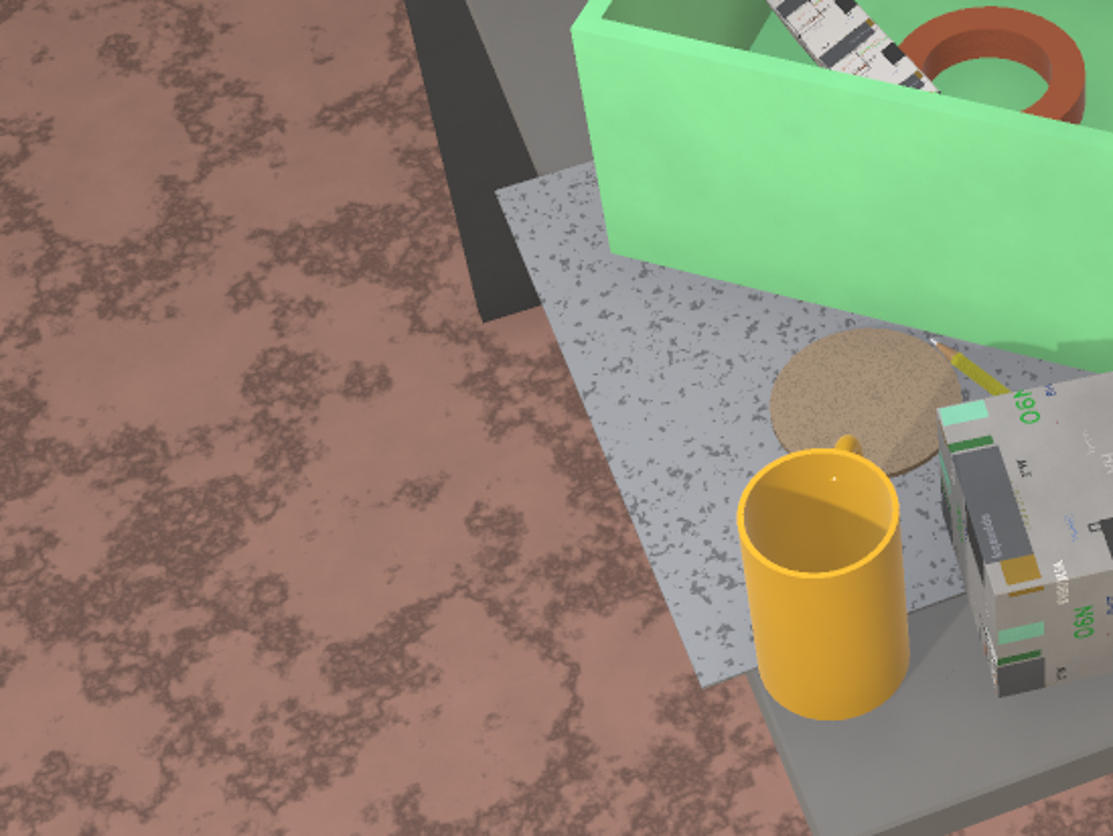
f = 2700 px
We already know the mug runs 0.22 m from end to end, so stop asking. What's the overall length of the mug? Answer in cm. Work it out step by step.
Actual size = 22.0 cm (your figure)
No estimate is needed, so the answer is 22.0 cm.
